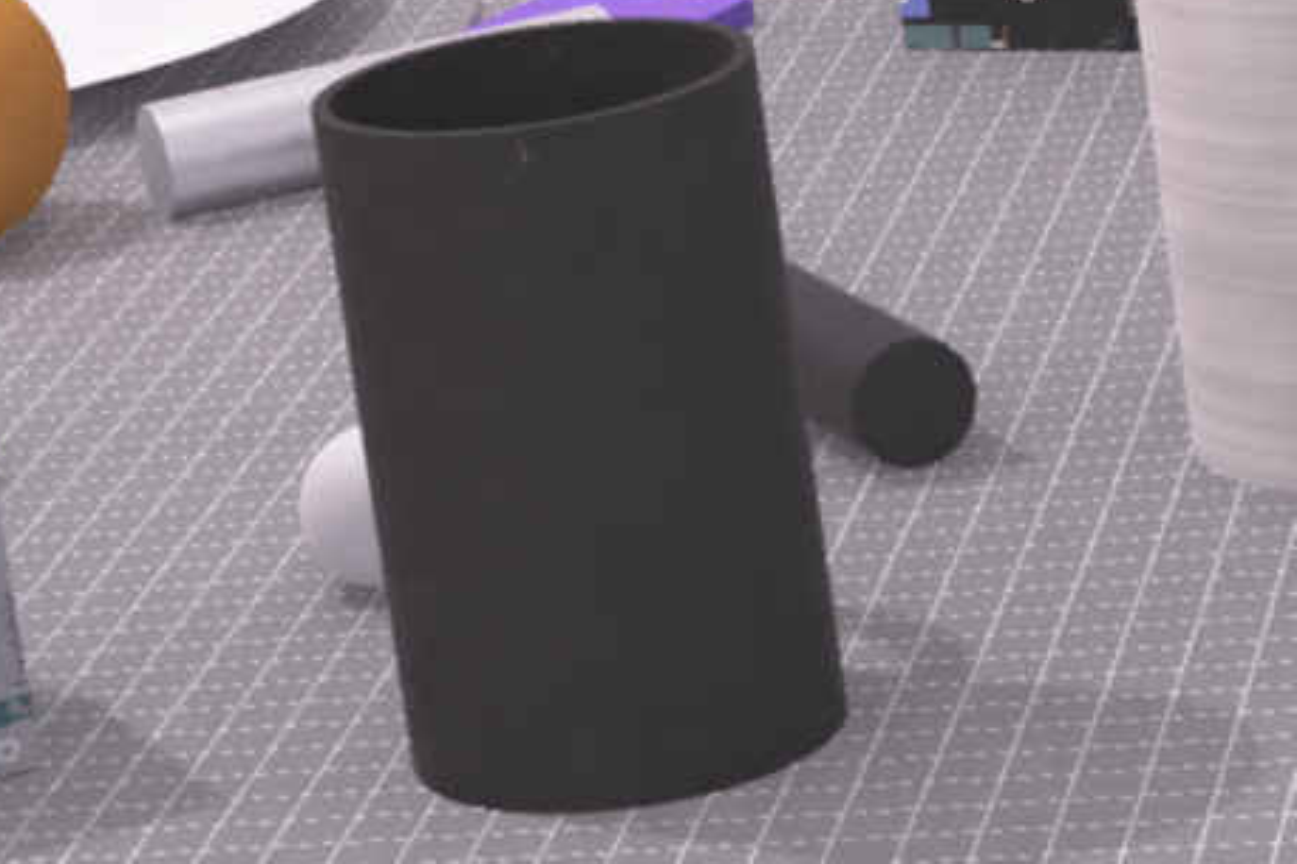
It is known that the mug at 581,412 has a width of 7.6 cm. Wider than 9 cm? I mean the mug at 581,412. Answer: no
